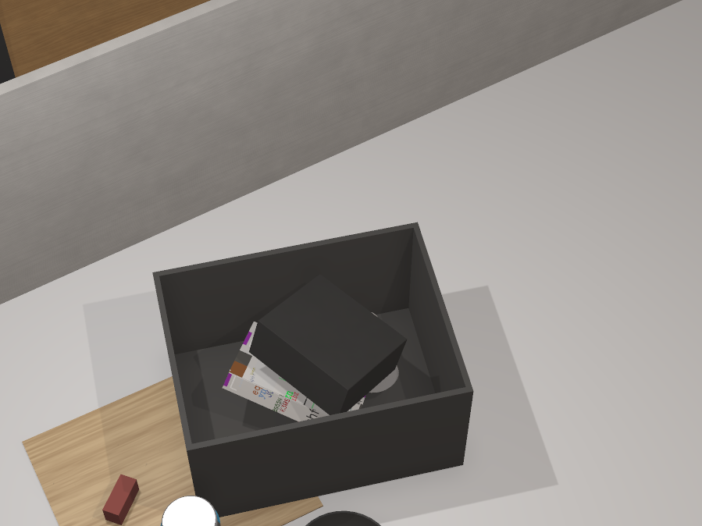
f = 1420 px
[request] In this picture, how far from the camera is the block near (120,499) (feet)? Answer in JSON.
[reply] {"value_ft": 6.8}
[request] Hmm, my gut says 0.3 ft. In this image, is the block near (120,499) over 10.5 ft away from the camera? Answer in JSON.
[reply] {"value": false}
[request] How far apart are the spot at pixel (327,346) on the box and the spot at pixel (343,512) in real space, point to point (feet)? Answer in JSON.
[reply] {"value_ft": 0.8}
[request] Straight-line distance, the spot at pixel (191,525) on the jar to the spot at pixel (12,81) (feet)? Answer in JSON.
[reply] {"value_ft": 2.3}
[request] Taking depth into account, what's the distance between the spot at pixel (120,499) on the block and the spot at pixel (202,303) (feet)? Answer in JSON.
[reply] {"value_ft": 1}
